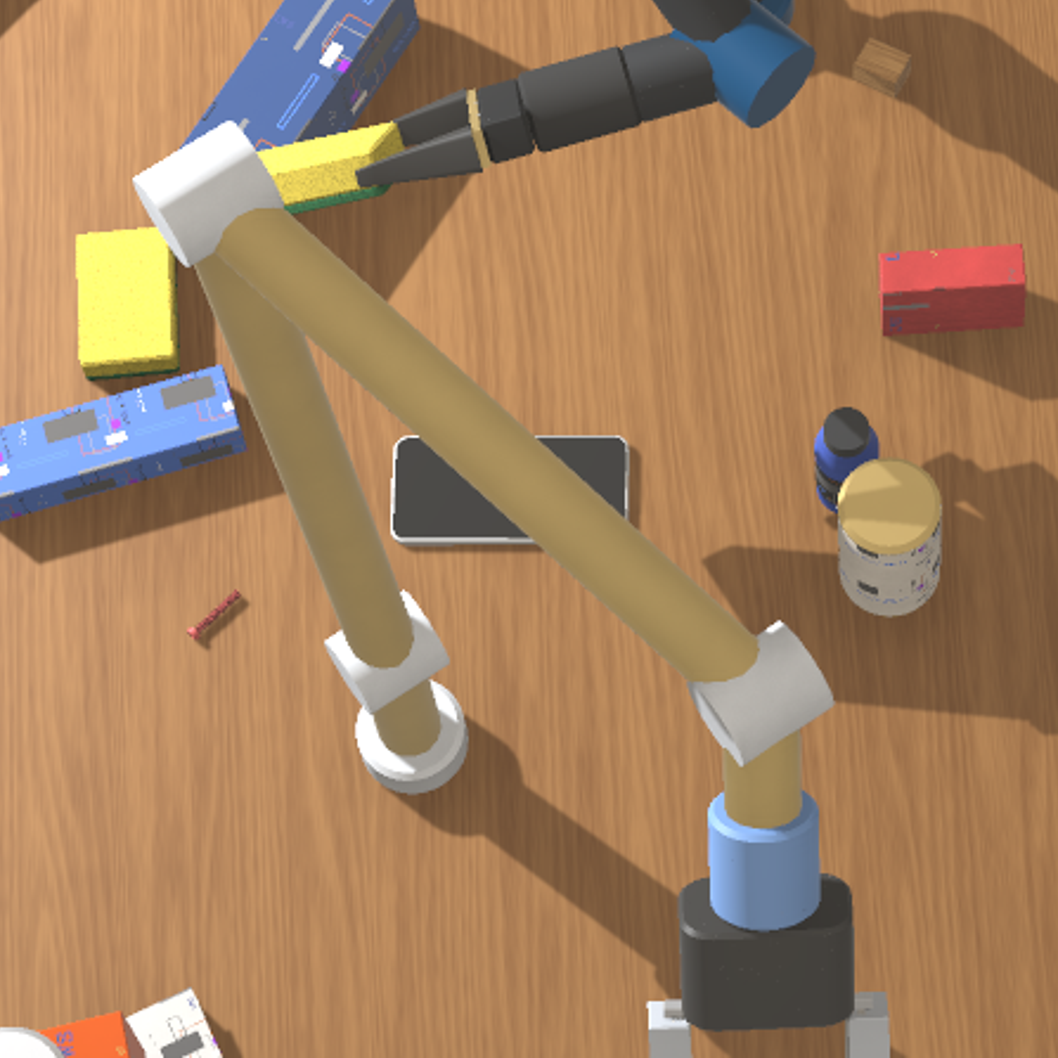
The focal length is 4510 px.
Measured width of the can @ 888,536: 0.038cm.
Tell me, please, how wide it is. 0.038cm can't be right. It looks like about 6cm.
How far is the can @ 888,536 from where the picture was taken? The can @ 888,536 sits about 285cm away.
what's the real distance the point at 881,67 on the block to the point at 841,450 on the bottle ~32cm
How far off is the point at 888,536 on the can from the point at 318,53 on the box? My estimate is 54cm.
